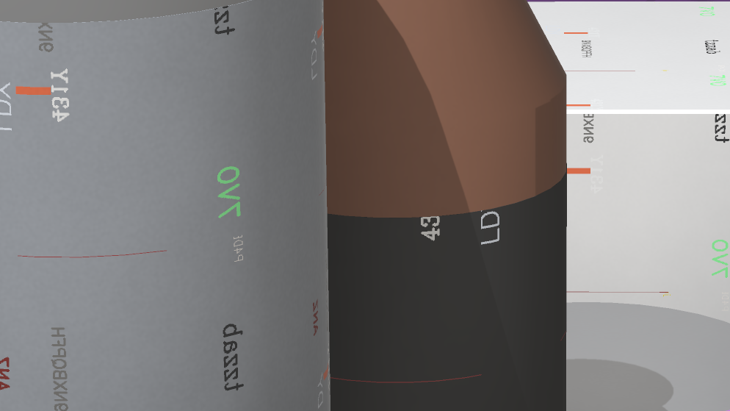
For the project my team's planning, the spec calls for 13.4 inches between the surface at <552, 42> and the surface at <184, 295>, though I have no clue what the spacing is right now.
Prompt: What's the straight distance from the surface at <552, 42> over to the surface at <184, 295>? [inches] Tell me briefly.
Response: Straight line: 13 inches.

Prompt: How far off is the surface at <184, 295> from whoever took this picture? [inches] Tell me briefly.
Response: Depth: 22.1 inches.

